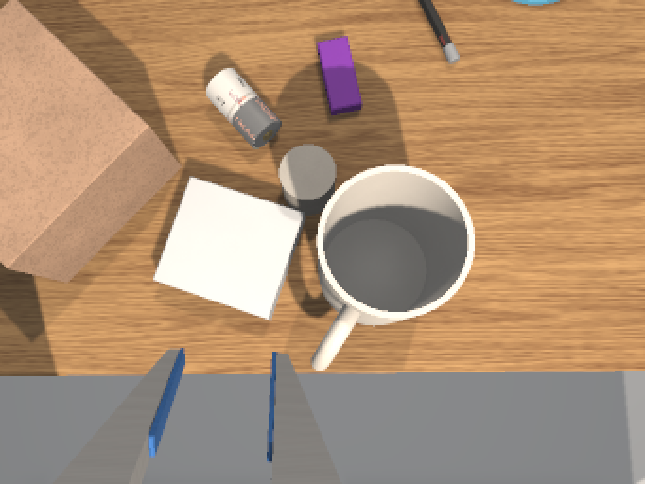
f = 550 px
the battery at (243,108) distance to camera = 14.4 in.
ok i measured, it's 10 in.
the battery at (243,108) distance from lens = 10 in.
